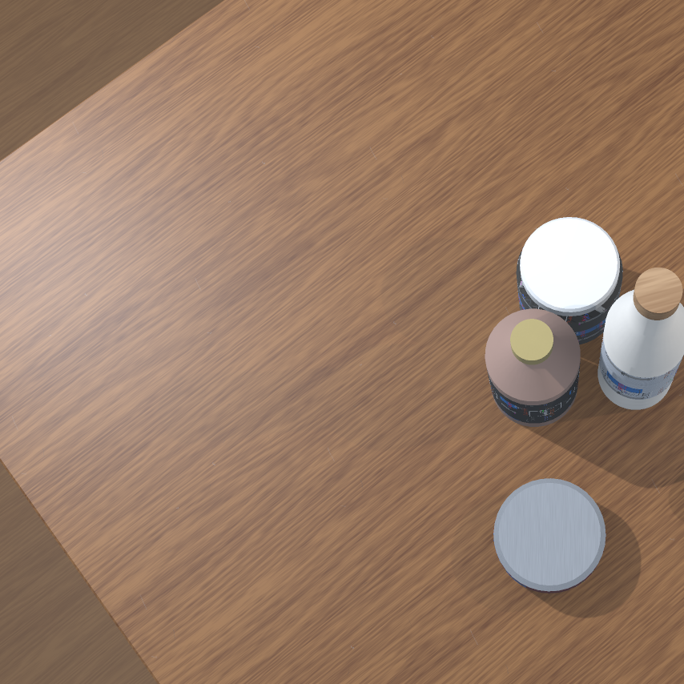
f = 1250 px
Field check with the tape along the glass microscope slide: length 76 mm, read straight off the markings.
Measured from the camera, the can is 944 mm away.
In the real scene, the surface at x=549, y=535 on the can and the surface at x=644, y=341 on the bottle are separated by 189 mm, point to point.
